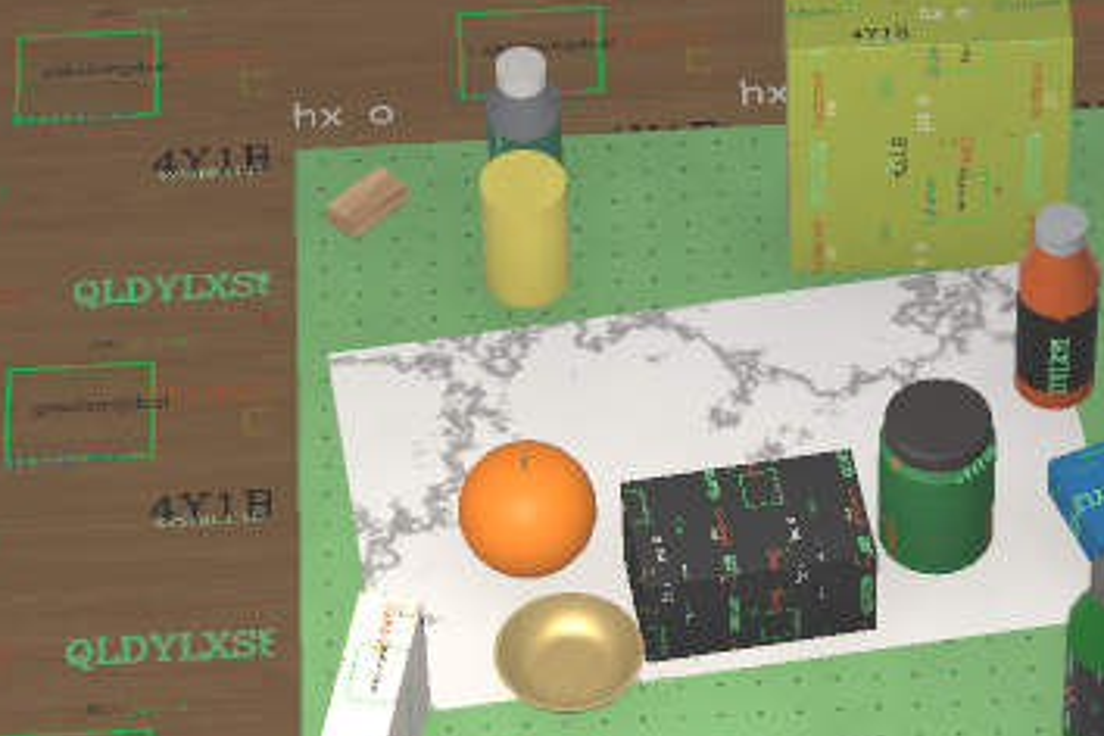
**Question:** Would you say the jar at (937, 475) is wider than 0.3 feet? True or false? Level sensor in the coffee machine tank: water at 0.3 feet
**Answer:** False.

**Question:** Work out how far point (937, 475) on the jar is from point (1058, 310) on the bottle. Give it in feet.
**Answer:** As the crow flies, point (937, 475) on the jar to point (1058, 310) on the bottle is 0.5 feet.

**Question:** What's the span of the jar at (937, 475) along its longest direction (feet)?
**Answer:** The overall length of the jar at (937, 475) works out to 0.4 feet.

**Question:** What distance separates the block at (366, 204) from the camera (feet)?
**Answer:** The camera sees the block at (366, 204) at a depth of 11.4 feet.

